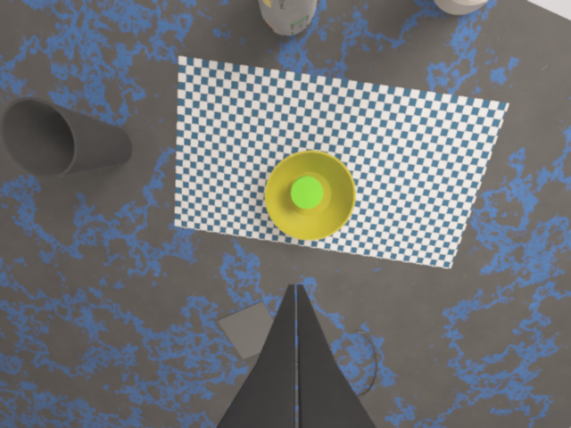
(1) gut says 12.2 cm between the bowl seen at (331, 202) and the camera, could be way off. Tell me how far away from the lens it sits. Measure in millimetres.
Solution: 346 millimetres
